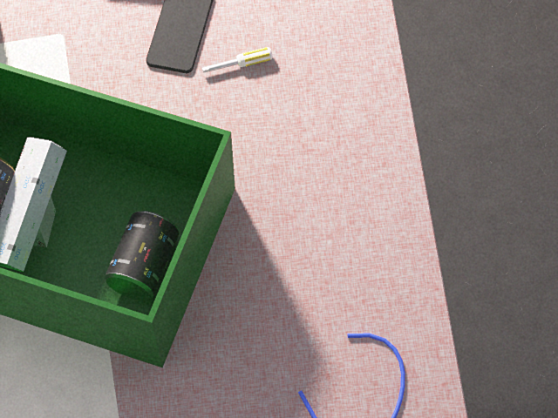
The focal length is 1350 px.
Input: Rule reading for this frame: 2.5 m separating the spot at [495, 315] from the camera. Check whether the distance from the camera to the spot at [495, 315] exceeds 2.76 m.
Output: no
